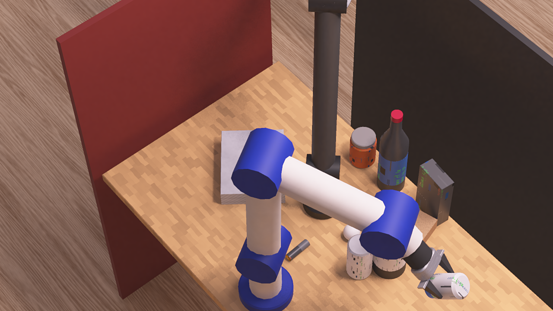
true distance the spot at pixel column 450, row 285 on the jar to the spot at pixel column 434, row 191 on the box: 0.42 m
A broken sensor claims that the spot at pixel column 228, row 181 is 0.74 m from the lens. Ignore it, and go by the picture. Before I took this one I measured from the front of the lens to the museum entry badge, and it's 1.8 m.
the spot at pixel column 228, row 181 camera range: 3.33 m
